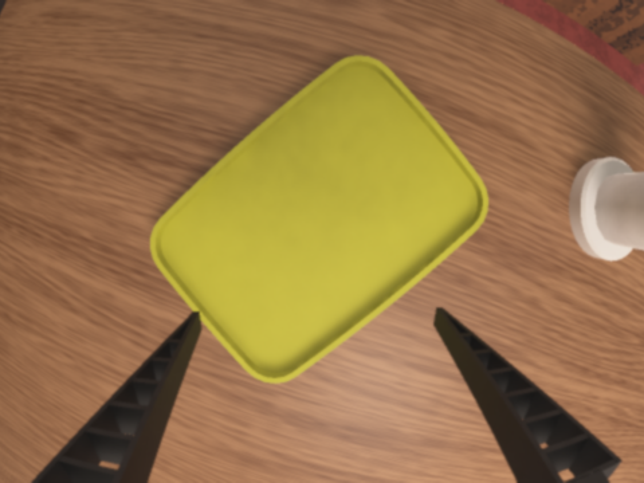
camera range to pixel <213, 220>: 10 inches
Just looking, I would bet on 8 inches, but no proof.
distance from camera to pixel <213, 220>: 10 inches
